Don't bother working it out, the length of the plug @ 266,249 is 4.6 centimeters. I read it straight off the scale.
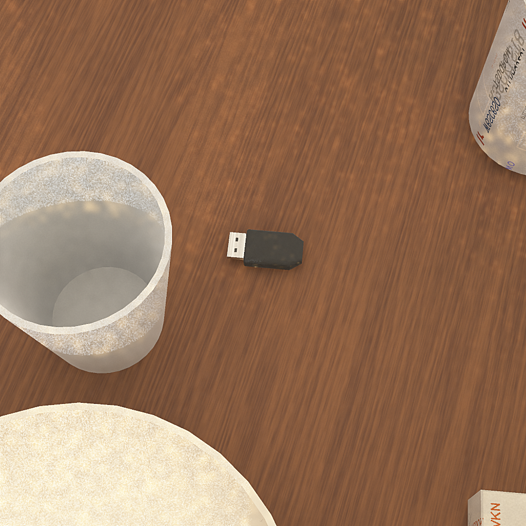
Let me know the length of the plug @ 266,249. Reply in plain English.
The true length of the plug @ 266,249, not its pixel size, is 4.6 centimeters.
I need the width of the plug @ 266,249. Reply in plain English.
The width of the plug @ 266,249 is 2.3 centimeters.
